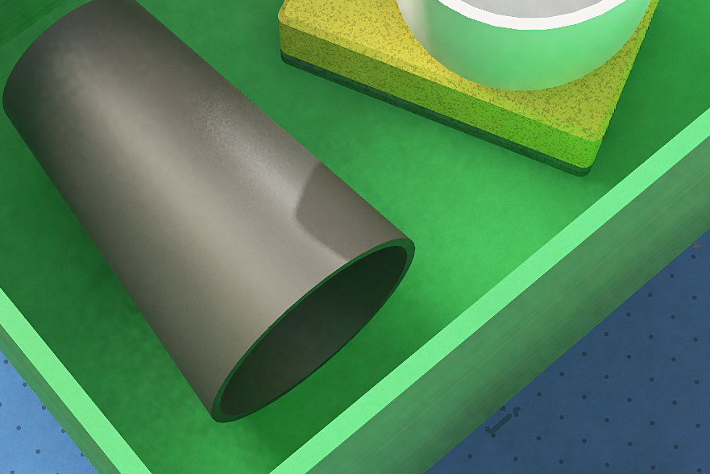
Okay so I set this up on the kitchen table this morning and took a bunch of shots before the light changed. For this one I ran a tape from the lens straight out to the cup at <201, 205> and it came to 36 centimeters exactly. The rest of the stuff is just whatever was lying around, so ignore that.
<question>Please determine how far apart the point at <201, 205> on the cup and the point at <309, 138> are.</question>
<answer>roughly 8 centimeters</answer>
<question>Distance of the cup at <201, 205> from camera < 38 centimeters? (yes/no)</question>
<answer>yes</answer>
